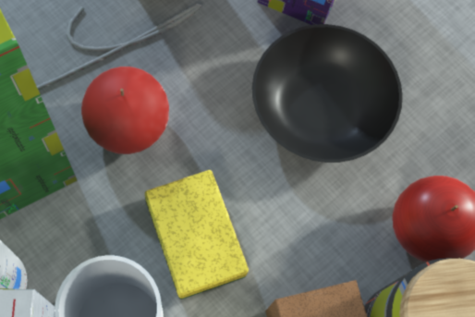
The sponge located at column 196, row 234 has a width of 6.4 centimeters.
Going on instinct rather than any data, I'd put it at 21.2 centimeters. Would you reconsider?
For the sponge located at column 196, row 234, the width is 6.4 centimeters.
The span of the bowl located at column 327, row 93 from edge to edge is 13.5 centimeters.
